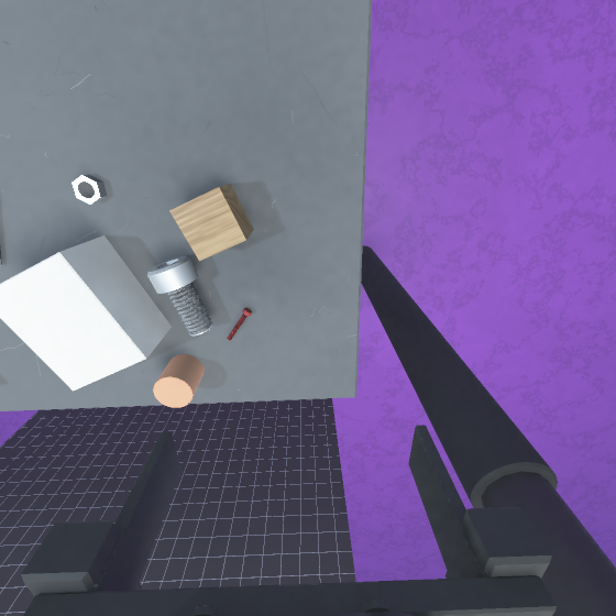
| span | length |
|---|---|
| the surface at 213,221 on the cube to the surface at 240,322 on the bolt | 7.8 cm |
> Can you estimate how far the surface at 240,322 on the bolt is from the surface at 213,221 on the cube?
7.8 cm.
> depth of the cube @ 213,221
16.7 cm.
